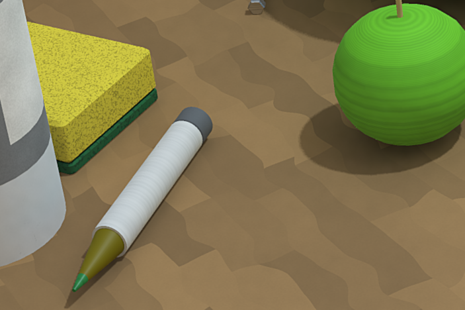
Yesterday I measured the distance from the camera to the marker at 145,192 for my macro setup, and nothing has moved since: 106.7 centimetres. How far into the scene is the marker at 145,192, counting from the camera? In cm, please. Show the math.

Distance = 106.7 cm (as stated)
So the depth is 106.7 cm.
